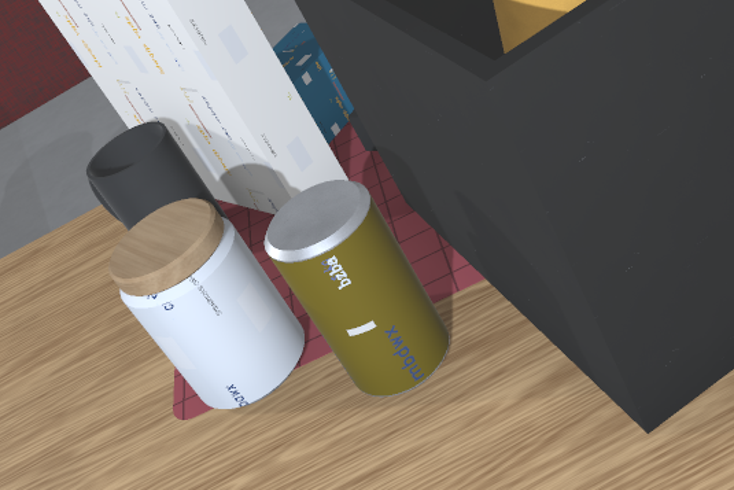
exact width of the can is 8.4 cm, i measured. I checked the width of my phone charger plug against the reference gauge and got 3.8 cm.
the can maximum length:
17.7 cm
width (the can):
8.4 cm
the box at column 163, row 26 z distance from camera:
96.1 cm
